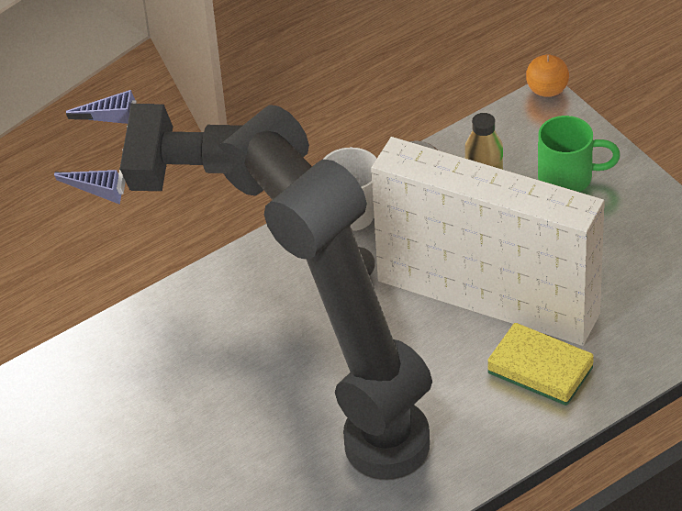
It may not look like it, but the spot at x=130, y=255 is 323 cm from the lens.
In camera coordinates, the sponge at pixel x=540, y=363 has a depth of 233 cm.
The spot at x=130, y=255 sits 323 cm from the camera.
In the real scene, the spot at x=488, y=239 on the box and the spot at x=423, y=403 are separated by 17 cm, point to point.
